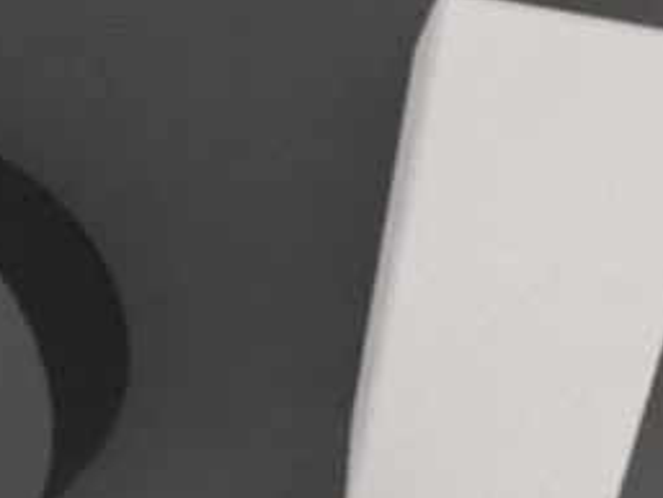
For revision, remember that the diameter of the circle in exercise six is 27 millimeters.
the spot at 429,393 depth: 118 millimeters
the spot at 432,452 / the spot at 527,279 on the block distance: 36 millimeters
